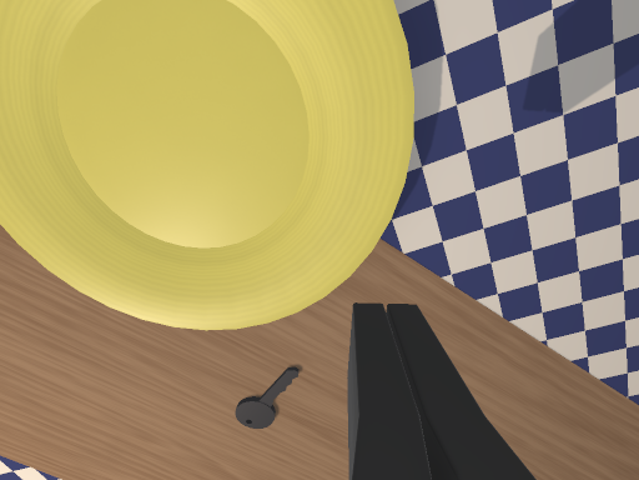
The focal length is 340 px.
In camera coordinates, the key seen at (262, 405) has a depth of 0.2 meters.
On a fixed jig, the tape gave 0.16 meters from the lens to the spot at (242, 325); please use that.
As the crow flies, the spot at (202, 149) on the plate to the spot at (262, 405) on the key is 0.15 meters.
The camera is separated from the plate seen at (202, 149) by 0.14 meters.
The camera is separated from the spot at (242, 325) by 0.16 meters.
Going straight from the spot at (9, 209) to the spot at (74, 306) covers 0.06 meters.
